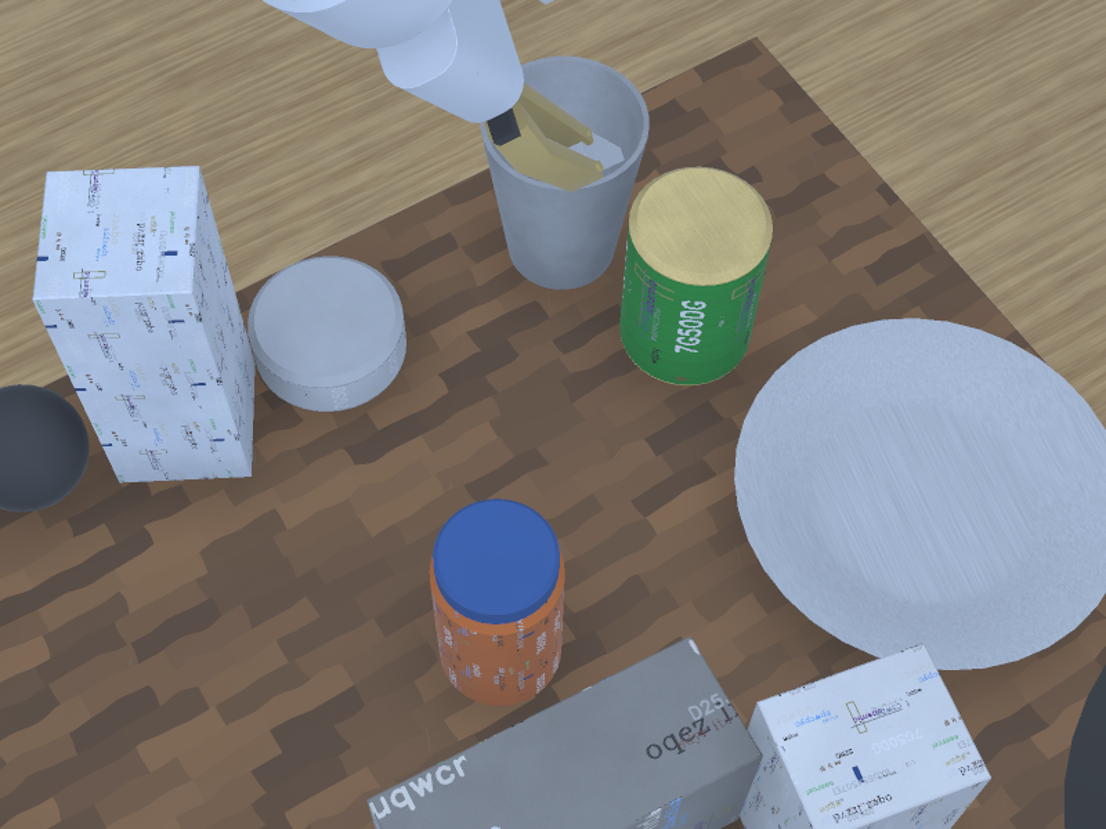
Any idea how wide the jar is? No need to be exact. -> 0.06 meters
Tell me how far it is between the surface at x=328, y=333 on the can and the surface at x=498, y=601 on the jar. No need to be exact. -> 0.23 meters
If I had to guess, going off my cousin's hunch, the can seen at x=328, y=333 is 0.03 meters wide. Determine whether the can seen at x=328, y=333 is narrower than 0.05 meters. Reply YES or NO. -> NO
